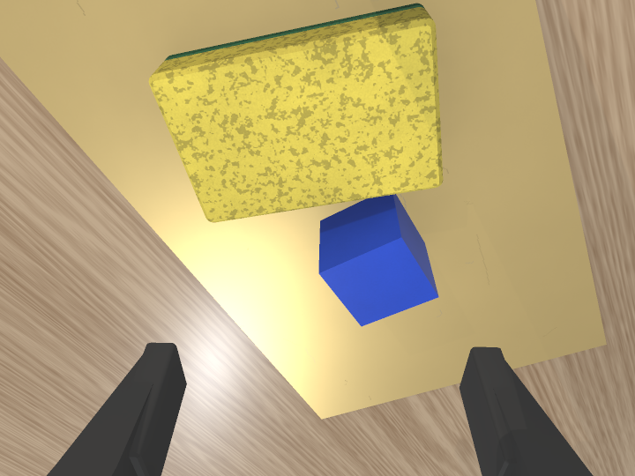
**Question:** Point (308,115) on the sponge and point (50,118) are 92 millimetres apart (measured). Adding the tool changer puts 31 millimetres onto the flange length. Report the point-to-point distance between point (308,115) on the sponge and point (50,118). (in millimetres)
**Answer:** 92 millimetres

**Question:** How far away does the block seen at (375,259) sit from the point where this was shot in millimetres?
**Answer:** 155 millimetres

